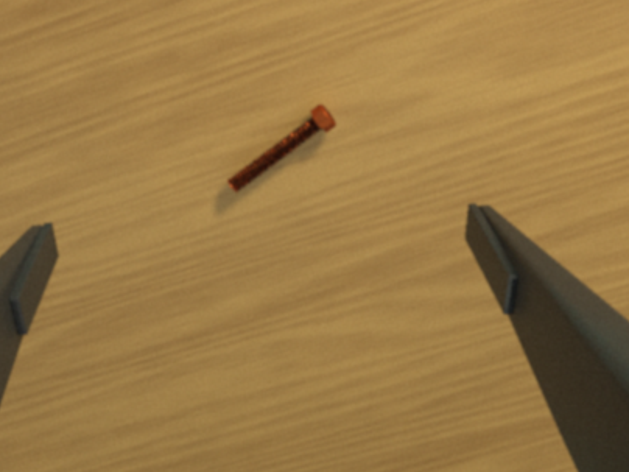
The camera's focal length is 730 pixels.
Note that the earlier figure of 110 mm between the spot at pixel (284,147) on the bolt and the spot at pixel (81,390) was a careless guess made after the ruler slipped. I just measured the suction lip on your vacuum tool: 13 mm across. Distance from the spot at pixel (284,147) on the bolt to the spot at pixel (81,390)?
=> 136 mm
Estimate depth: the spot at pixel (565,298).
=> 113 mm
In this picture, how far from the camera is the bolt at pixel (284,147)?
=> 243 mm
